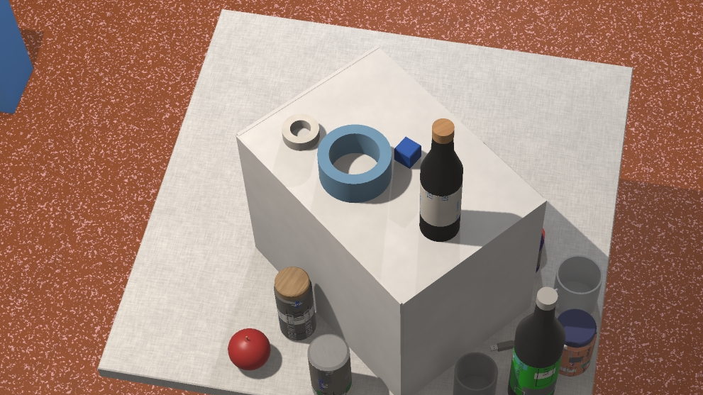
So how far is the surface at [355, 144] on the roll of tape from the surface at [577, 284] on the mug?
approximately 0.5 meters
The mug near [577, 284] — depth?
approximately 2.28 meters
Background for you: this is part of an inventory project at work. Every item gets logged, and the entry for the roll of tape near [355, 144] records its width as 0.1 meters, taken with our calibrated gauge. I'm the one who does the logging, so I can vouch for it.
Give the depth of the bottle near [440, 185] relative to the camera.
approximately 1.7 meters
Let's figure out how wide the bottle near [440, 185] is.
approximately 0.05 meters
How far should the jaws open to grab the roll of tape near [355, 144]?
0.1 meters
